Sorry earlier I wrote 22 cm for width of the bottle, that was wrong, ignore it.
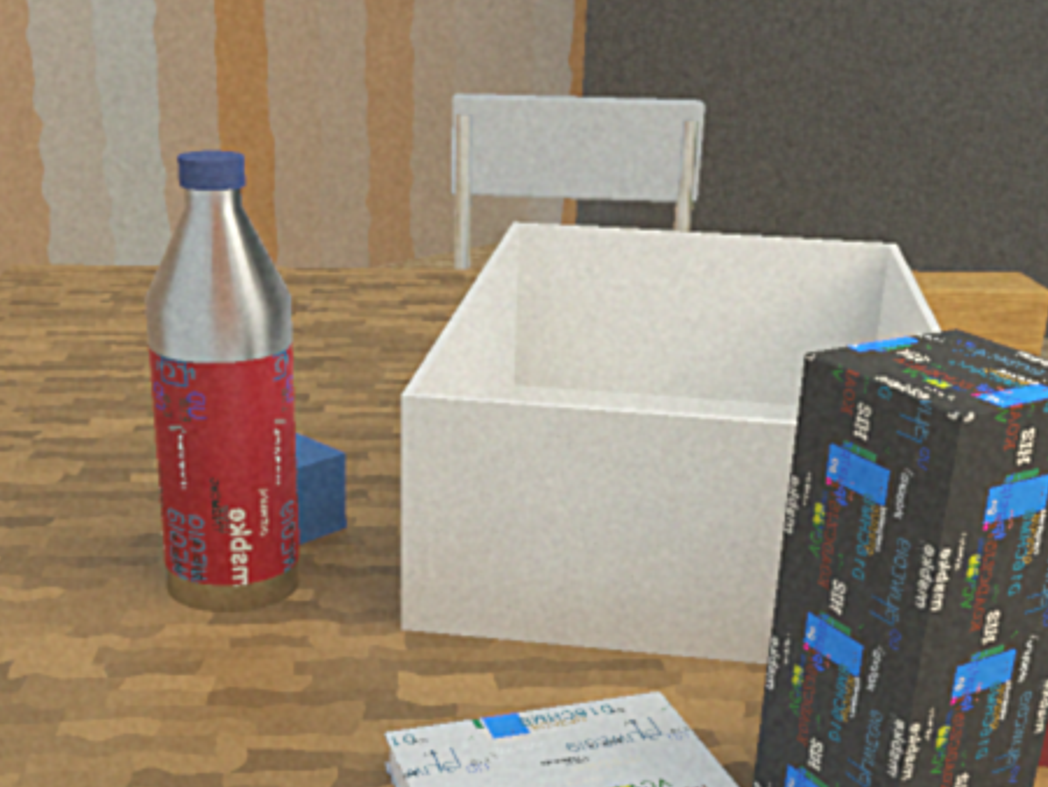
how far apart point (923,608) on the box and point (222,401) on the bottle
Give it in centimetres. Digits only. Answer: 34.3
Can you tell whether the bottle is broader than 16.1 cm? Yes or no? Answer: No.
